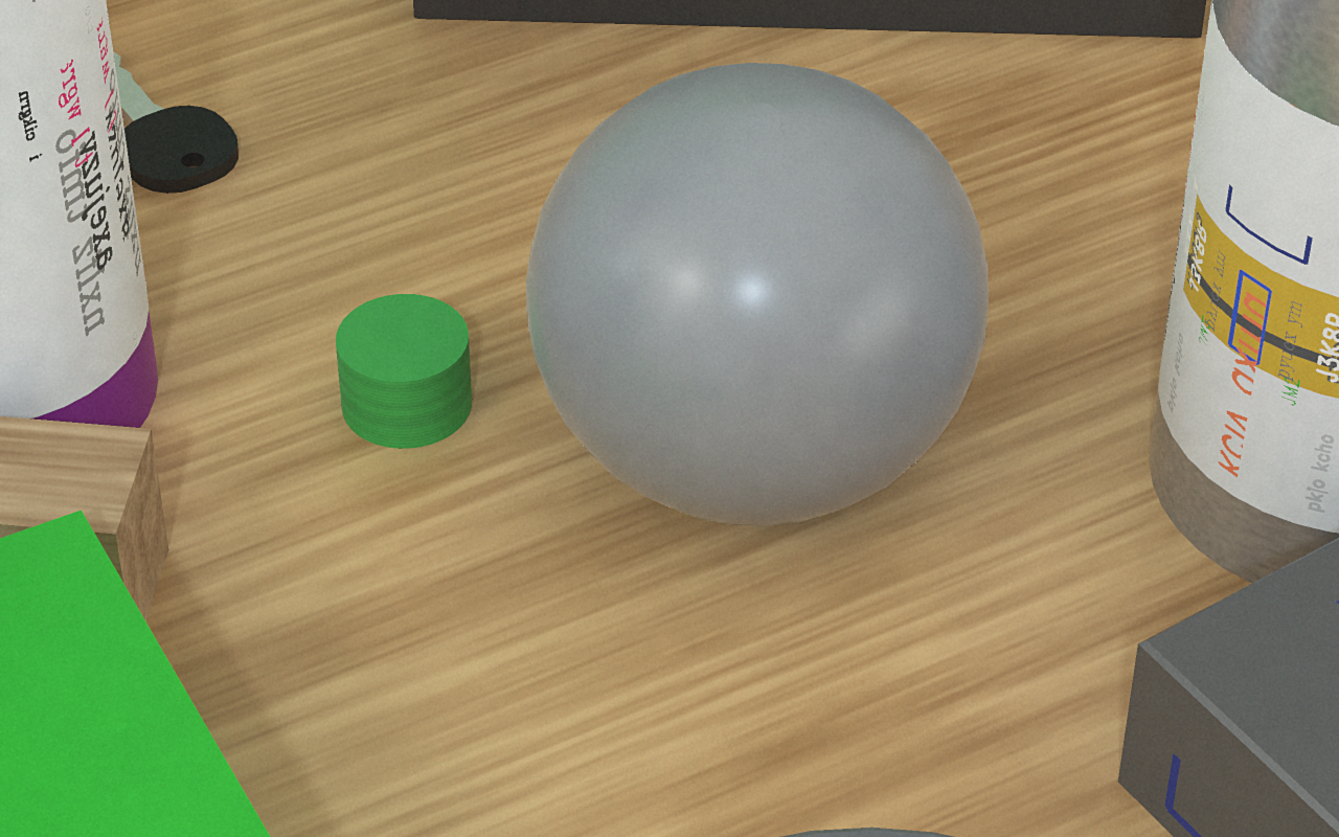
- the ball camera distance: 45 cm.
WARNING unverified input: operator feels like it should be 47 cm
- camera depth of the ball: 45 cm.
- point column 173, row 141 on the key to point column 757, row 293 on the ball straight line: 15 cm.
